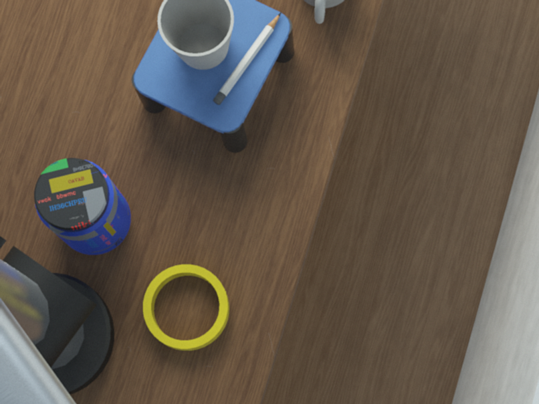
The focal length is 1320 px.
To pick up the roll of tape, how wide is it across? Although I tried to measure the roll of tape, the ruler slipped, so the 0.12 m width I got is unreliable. 0.1 m
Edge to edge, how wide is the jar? 0.08 m
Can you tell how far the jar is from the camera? 1.36 m
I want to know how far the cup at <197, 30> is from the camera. 1.45 m
